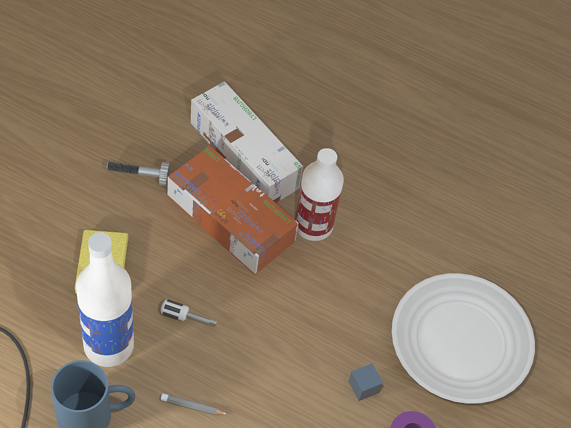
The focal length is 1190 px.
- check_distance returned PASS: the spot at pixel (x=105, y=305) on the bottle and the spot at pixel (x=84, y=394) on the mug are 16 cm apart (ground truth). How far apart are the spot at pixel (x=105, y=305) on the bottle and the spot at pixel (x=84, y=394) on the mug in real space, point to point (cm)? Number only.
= 16
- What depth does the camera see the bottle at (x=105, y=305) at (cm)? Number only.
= 133
